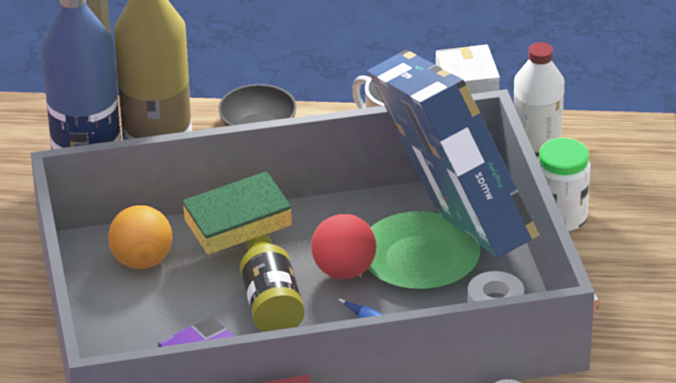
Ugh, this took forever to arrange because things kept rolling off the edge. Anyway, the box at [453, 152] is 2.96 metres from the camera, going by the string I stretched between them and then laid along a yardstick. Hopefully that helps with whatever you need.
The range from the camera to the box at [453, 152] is 2.96 metres.
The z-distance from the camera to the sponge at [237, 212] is 3.16 metres.
